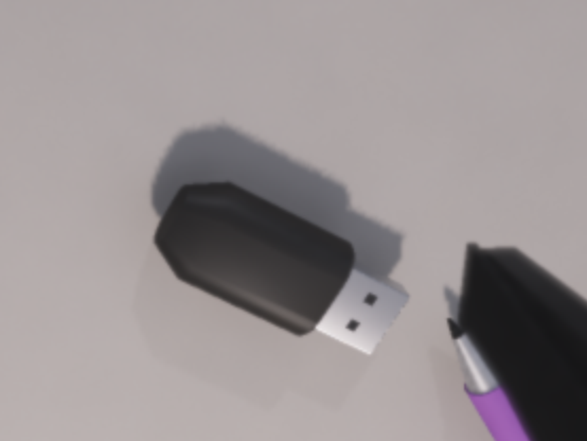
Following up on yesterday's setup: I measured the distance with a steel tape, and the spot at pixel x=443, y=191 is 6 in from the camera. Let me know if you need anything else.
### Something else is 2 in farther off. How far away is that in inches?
8 in

